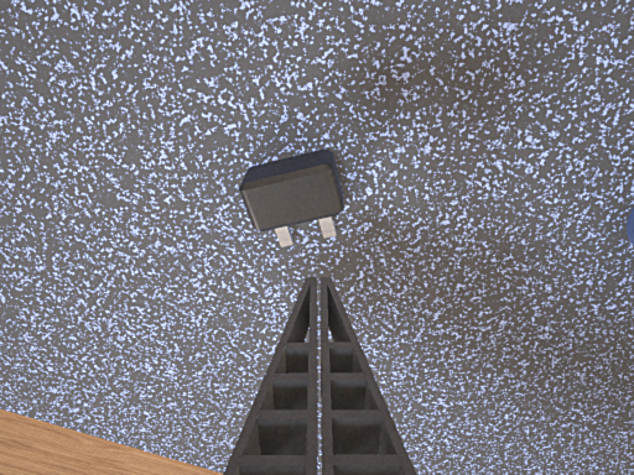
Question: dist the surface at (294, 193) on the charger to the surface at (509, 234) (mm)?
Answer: 117 mm

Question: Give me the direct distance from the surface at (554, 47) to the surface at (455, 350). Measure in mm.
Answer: 173 mm

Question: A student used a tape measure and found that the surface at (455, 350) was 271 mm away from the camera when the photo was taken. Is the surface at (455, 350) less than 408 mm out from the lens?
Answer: yes

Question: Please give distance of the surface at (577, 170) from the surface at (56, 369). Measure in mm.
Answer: 330 mm

